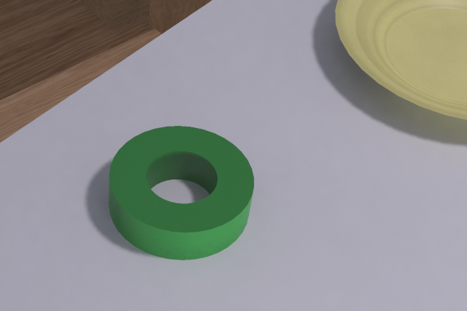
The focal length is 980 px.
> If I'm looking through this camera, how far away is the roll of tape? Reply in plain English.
The roll of tape is at a depth of 41.9 cm.
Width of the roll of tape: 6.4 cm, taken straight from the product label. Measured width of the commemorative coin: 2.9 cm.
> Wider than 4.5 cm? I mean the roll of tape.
Yes.
